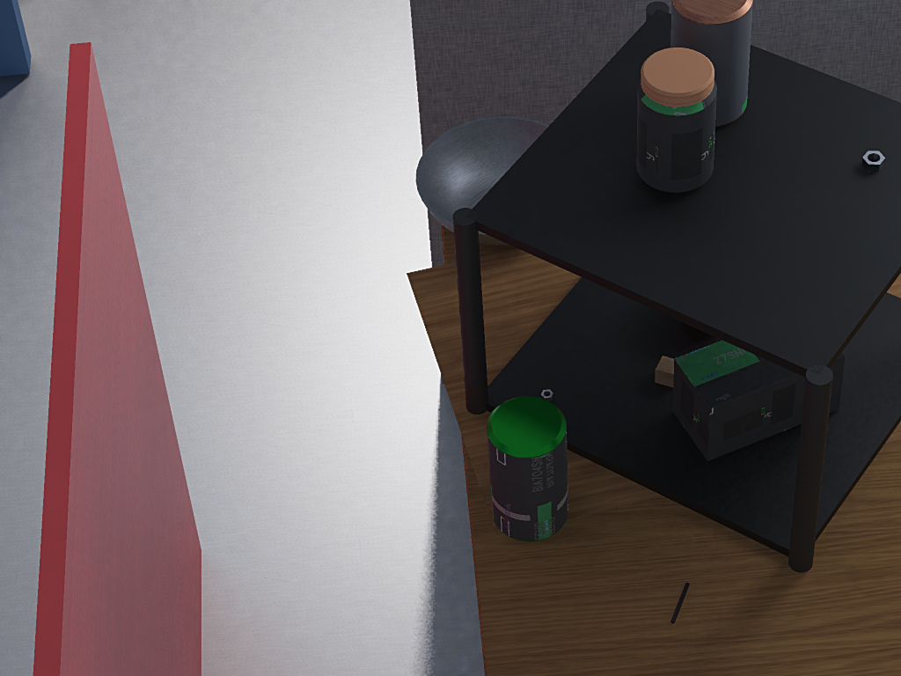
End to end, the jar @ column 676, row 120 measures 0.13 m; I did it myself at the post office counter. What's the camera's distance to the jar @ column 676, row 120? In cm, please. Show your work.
True span: about 13.0 cm (given)
Edge pixels: (677, 47), (677, 192)
Span in the image = 192 - 47 = 145 px
Focal length: about 2330 px
Distance = focal length * true span / span in the image = 2330 * 13.0 / 145 = 208.9 cm
